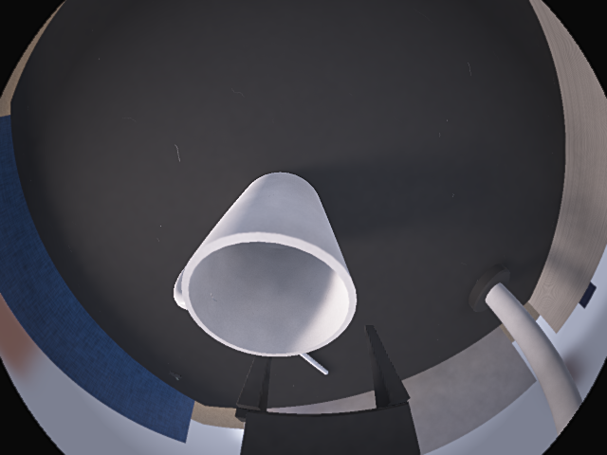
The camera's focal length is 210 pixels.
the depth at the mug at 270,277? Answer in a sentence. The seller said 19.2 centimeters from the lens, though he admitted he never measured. The mug at 270,277 sits about 14.2 centimeters away.
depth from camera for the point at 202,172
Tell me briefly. Maybe 15.1 centimeters.
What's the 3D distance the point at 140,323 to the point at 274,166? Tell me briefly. About 33.1 centimeters apart.
